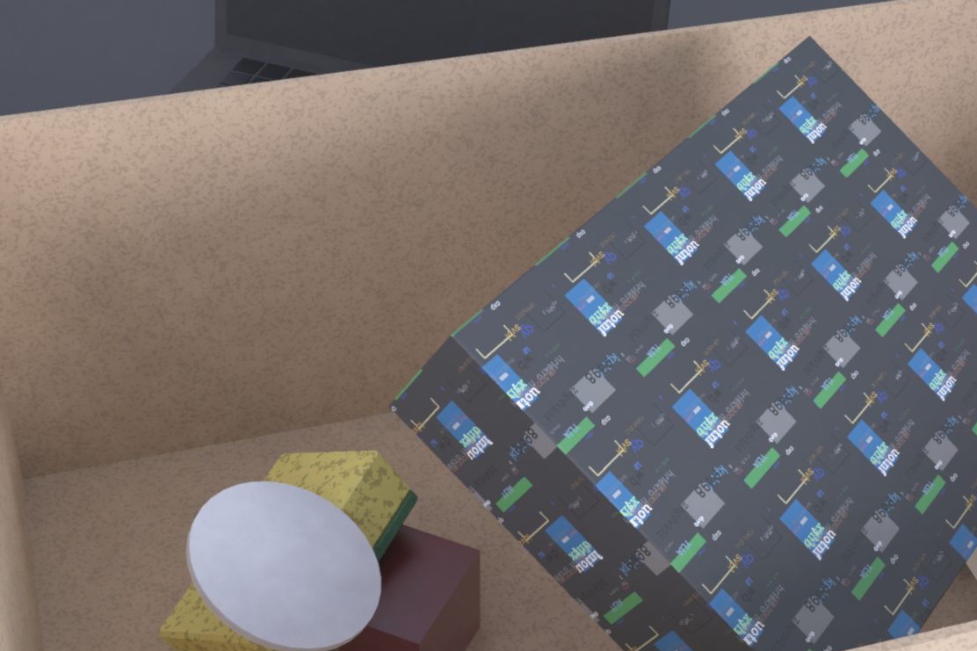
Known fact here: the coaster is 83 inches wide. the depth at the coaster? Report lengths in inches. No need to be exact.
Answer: 31 inches
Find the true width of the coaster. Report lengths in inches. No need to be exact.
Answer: About 3 inches, going by the photo. Is 83 inches a typo?
